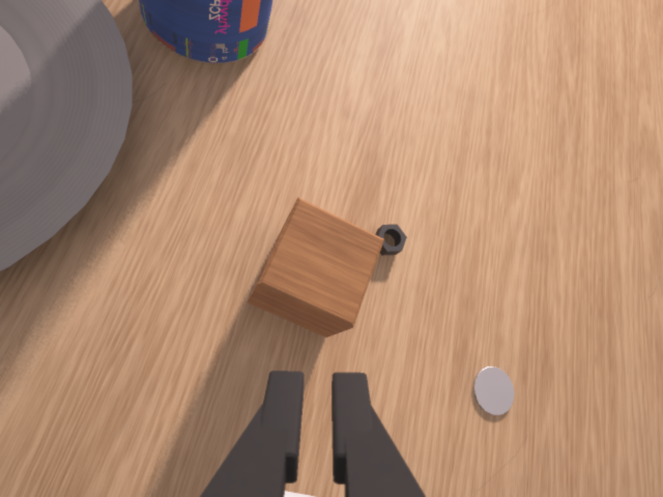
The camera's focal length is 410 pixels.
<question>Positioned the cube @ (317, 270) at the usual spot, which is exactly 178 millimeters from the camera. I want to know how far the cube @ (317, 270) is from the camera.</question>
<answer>178 millimeters</answer>
